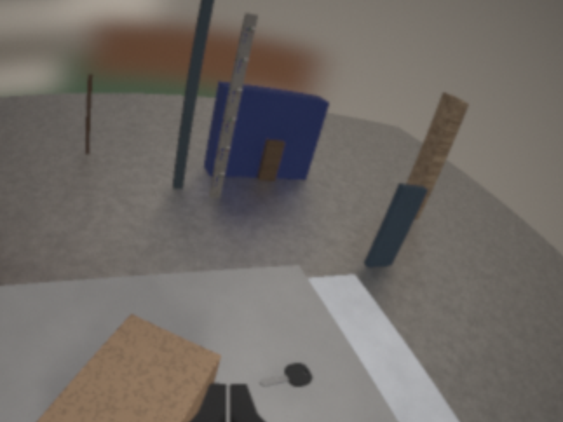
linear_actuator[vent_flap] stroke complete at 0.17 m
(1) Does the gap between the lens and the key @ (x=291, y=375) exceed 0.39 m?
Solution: no
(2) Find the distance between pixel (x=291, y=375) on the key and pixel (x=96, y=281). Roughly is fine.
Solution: roughly 0.21 m
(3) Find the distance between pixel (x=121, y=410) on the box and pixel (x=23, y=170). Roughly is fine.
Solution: roughly 2.68 m
